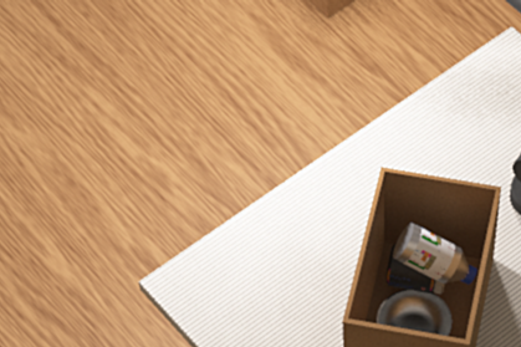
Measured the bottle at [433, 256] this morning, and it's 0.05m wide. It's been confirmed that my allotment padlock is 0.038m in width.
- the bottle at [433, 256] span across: 0.05m
